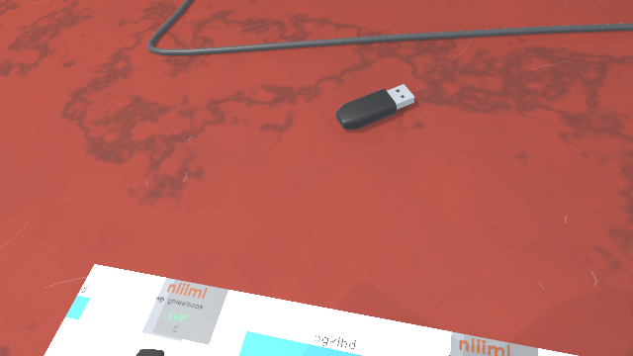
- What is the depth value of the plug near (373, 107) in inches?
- 9.3 inches
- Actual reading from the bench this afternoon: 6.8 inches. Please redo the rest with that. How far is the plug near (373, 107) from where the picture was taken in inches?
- 6.8 inches
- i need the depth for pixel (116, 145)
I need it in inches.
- 7.4 inches
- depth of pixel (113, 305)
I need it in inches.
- 5.7 inches
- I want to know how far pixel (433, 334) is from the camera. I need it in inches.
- 5 inches
